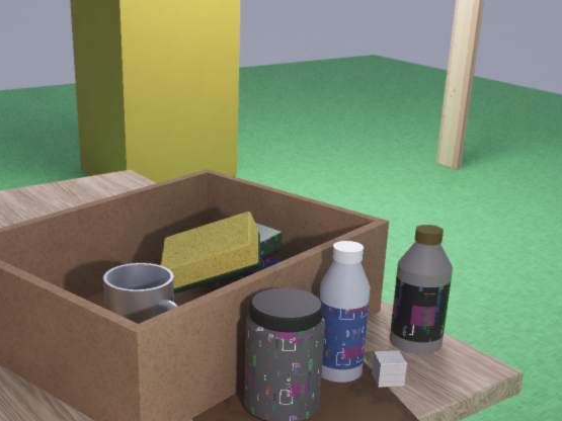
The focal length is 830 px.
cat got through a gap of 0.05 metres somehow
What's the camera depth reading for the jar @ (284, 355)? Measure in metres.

0.767 metres

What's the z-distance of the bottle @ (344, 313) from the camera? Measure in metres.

0.847 metres

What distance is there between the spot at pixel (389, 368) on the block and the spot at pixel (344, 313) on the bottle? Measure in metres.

0.078 metres

